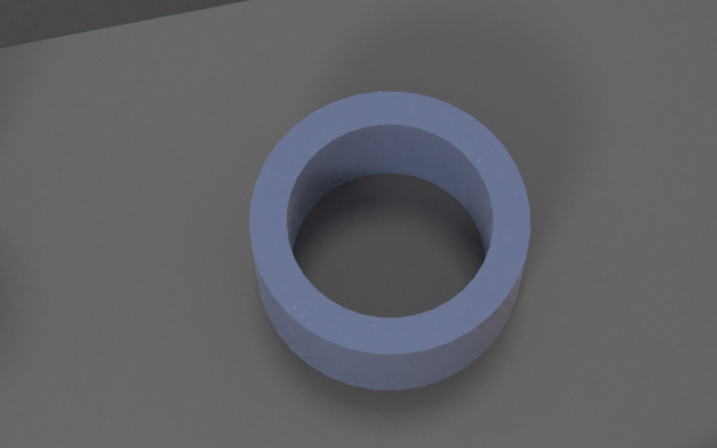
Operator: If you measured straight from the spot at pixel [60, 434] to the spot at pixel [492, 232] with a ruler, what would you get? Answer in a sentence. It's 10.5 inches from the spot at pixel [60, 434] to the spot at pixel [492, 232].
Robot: I get 10.5 inches.
